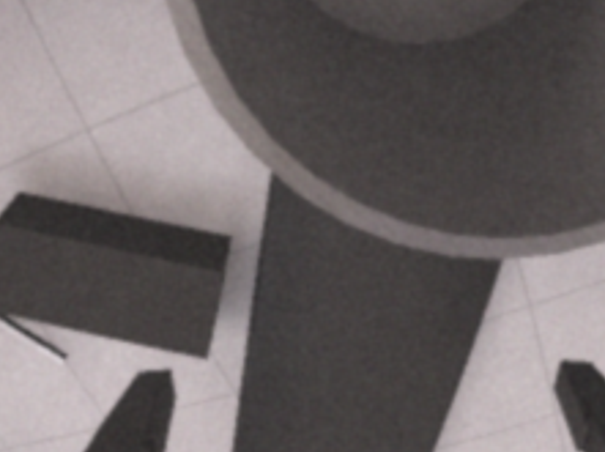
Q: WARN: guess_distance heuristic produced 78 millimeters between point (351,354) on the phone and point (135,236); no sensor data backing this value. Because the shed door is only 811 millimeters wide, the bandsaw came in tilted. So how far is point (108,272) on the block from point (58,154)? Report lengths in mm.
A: 38 millimeters
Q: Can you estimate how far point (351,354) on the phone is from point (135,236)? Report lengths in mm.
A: 75 millimeters
